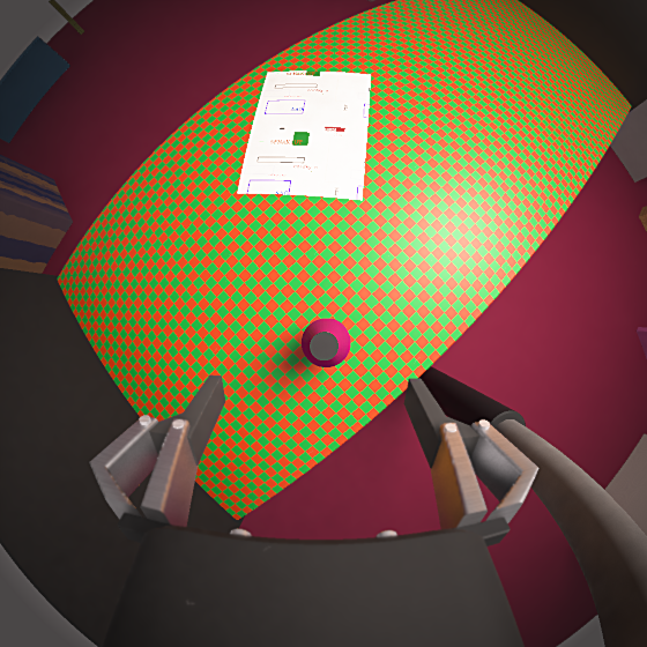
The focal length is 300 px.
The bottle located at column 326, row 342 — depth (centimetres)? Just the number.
31.1

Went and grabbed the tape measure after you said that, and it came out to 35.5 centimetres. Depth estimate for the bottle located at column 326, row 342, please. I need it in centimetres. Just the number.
35.5

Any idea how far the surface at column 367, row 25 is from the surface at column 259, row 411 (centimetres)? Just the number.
97.8

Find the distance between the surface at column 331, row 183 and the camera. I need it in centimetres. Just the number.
51.6

